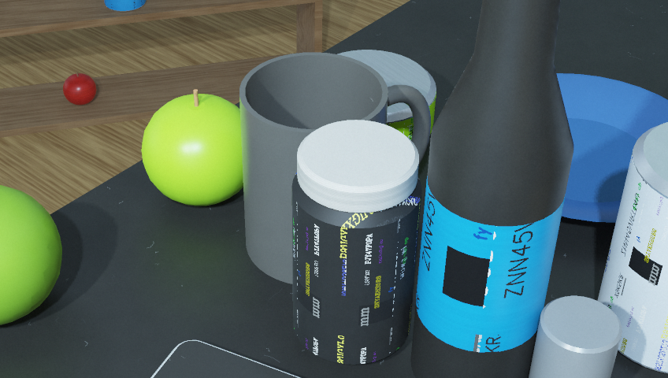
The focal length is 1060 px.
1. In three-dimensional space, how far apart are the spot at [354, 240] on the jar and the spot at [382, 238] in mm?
~13 mm.
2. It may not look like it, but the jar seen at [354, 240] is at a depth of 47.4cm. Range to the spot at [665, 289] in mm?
~496 mm.
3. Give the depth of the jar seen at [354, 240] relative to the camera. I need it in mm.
474 mm.
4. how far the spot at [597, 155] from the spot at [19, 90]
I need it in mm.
~1923 mm.
